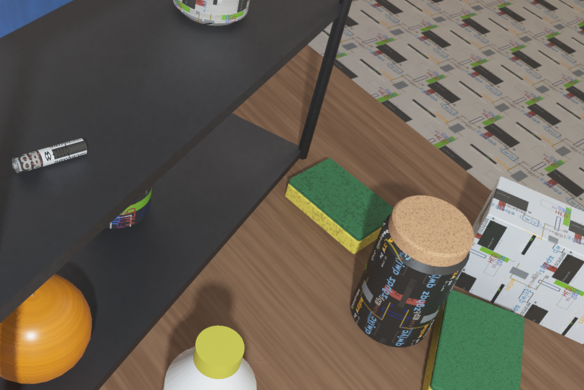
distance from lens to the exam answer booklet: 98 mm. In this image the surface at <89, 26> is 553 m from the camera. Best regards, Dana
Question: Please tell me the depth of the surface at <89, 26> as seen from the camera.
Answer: I think there's been a mix-up: it looks like 553 mm, not 553 m.

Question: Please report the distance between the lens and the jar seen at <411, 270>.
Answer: 560 mm

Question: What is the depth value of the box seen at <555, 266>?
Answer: 641 mm

